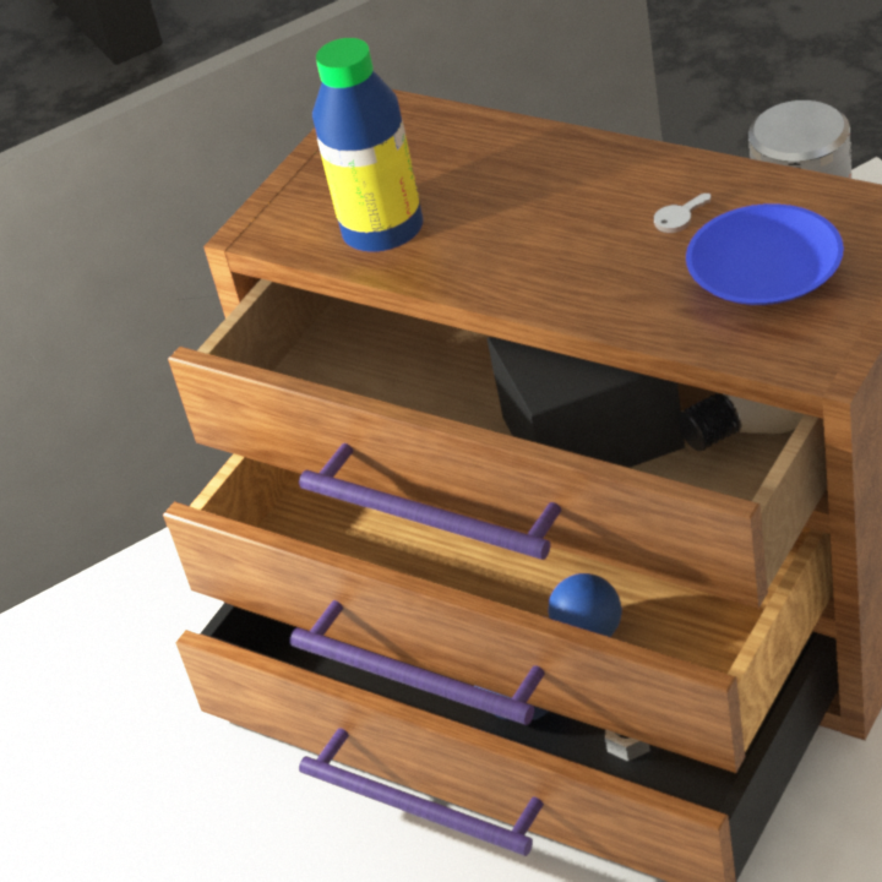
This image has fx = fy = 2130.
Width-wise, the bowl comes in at 86 millimeters.
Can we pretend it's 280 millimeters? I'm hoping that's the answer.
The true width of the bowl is 86 millimeters.
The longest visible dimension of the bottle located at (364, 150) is 127 millimeters.
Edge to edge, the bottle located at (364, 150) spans 49 millimeters.
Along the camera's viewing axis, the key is 1228 millimeters out.
